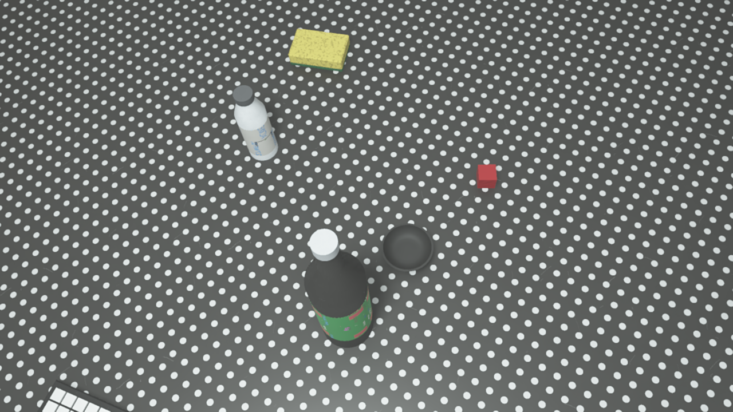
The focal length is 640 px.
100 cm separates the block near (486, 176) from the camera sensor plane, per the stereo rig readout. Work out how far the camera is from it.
From what you told me, 100 cm.
